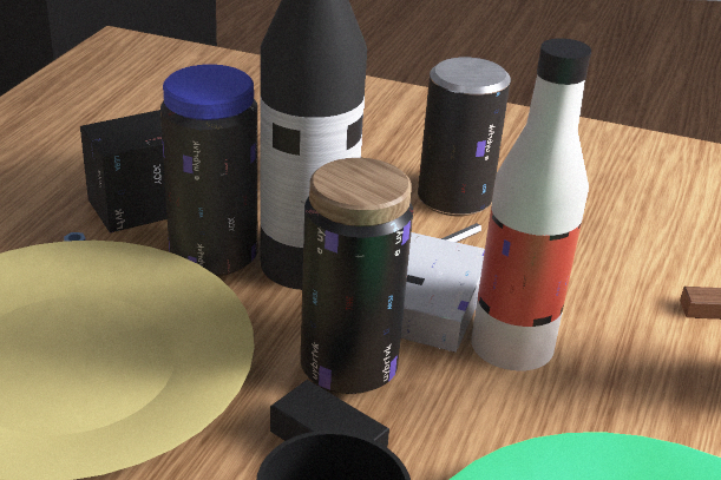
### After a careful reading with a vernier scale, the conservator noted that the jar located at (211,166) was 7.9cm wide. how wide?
7.9cm

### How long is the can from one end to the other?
~15cm

